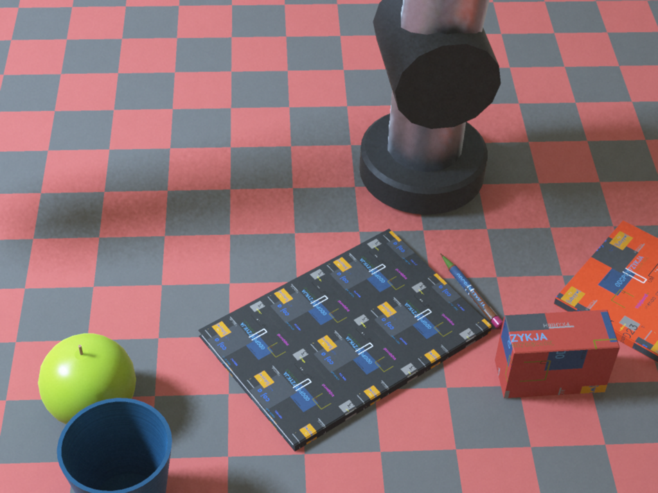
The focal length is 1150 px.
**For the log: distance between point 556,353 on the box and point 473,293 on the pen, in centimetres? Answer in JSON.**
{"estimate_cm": 12.5}

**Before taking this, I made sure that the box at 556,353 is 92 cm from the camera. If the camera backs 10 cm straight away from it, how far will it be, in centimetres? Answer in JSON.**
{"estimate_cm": 102}

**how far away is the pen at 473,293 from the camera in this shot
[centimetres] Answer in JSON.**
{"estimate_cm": 102.8}

